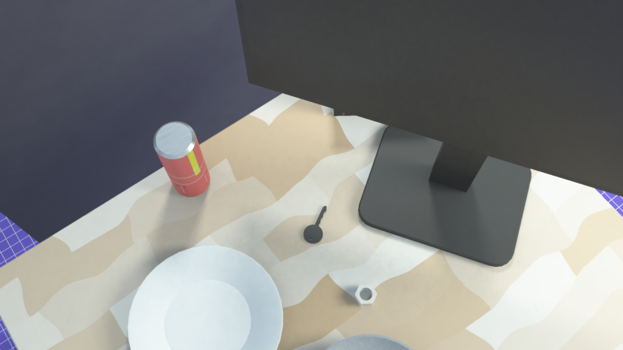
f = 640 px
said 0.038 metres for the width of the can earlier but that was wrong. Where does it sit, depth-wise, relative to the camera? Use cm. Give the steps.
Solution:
Real size ≈ 5.1 cm
Endpoints: (164, 168), (200, 150)
Apparent size = √((200 - 164)² + (168 - 150)²) = 40 px
Depth = focal length · real size / apparent size = 640 · 5.1 / 40 = 81.6 cm
